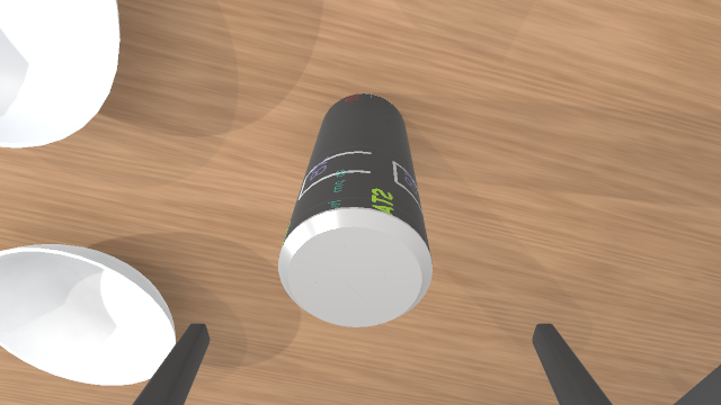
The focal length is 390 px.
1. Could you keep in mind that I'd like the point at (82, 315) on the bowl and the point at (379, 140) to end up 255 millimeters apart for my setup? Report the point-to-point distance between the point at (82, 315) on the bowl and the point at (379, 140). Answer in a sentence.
The distance is about 322 millimeters.
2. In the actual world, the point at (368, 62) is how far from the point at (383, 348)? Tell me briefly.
250 millimeters or so.
